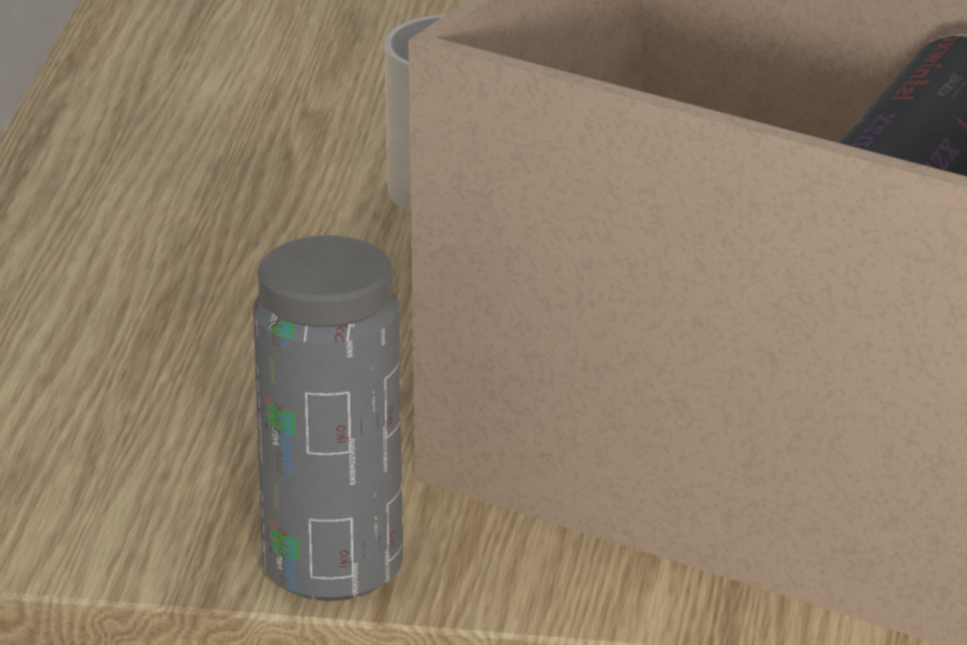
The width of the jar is 0.06 meters.
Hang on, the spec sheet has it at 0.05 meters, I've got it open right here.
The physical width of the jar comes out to 0.05 meters.
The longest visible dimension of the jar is 0.13 meters.
